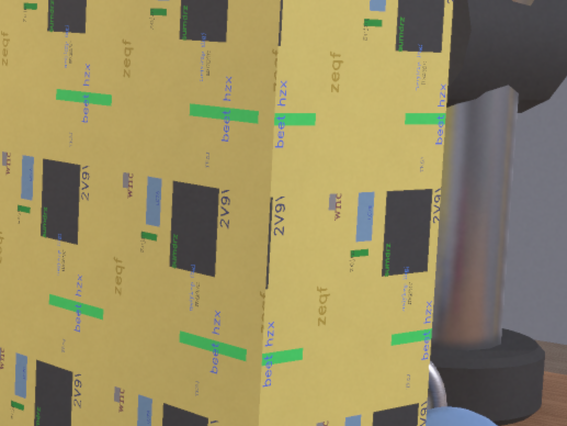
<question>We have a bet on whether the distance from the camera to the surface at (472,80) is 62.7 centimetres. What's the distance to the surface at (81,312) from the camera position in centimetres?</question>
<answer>36.8 centimetres</answer>
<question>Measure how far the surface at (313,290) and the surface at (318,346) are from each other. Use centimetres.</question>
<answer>1.3 centimetres</answer>
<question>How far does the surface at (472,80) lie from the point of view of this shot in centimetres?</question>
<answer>73.1 centimetres</answer>
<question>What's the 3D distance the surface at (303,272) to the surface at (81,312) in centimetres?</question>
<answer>6.9 centimetres</answer>
